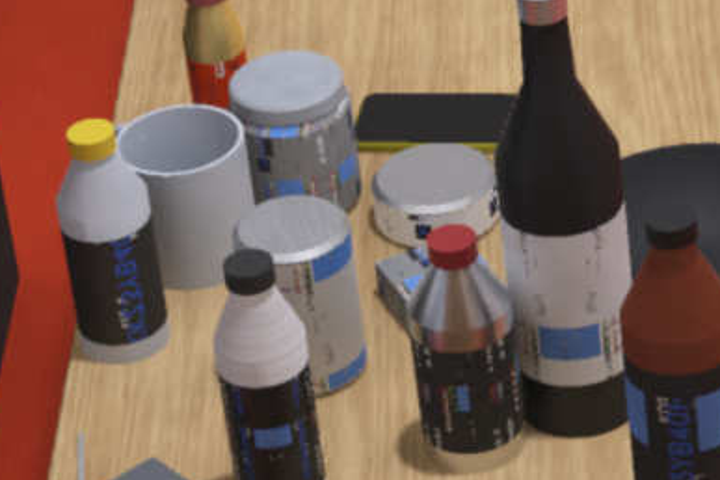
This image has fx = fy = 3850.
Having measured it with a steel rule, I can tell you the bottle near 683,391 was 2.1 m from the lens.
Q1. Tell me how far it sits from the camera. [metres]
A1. 2.1 m

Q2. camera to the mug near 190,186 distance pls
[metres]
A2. 2.4 m

